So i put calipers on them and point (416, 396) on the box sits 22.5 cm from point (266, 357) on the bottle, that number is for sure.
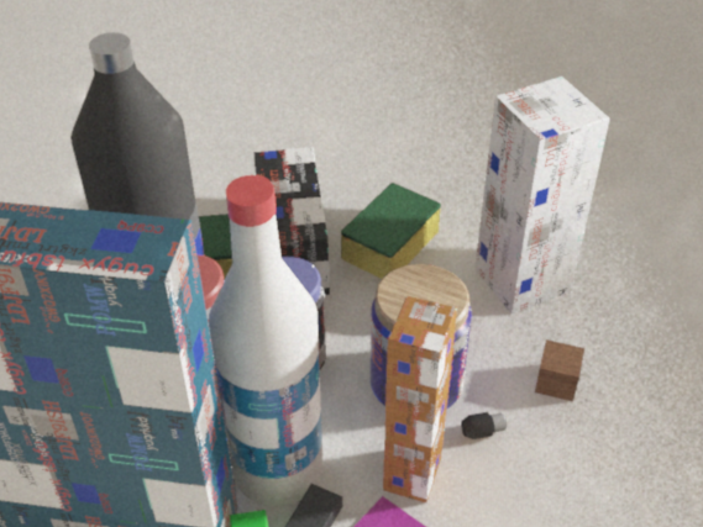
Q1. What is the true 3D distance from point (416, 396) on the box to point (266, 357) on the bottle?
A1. 22.5 cm

